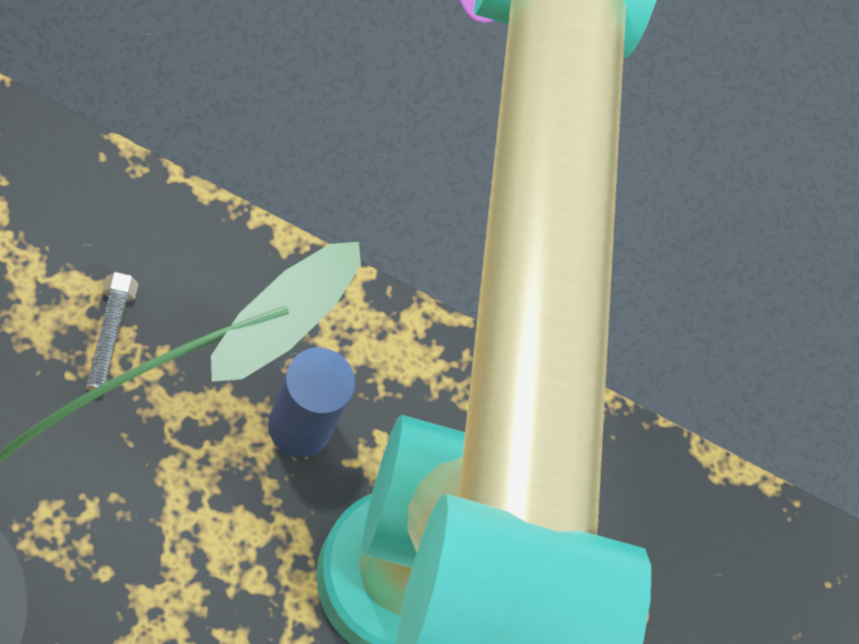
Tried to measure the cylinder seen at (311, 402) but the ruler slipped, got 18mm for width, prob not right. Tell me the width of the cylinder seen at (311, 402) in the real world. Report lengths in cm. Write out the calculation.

Distance from the camera ≈ 113.3 cm
Edges: (281, 387), (339, 417)
Apparent span = √((339 - 281)² + (417 - 387)²) = 65 px
Focal length ≈ 1900 px
True span = distance from the camera × apparent span / focal length = 113.3 × 65 / 1900 = 3.9 cm
